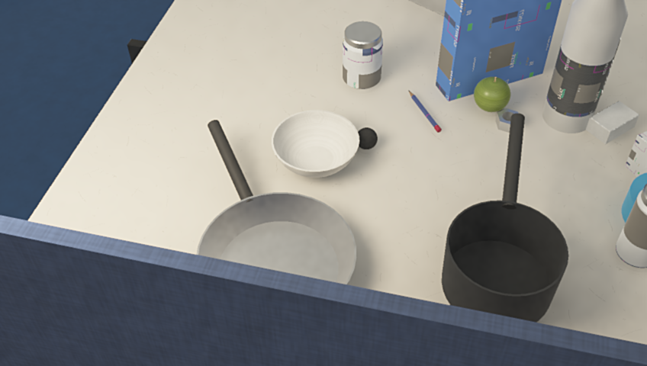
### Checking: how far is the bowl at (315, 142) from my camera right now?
1.322 meters

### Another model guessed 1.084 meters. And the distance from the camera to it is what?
1.322 meters

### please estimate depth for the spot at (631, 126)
1.333 meters

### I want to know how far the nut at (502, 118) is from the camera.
1.334 meters

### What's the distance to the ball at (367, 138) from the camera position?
1.287 meters

